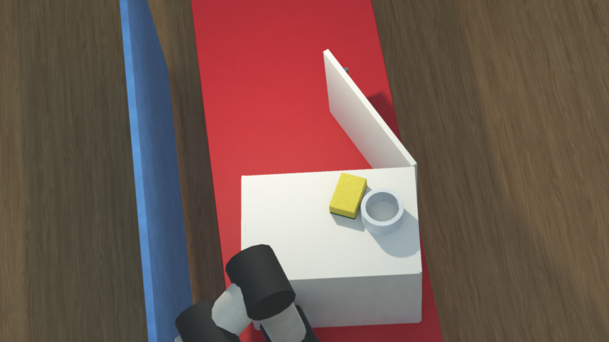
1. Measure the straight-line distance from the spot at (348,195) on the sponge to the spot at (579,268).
approx. 4 ft
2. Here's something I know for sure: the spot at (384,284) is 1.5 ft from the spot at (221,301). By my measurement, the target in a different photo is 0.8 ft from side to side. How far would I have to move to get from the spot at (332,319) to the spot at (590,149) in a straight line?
approx. 4.6 ft
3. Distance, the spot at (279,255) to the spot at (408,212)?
approx. 1 ft
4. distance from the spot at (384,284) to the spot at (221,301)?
1.5 ft
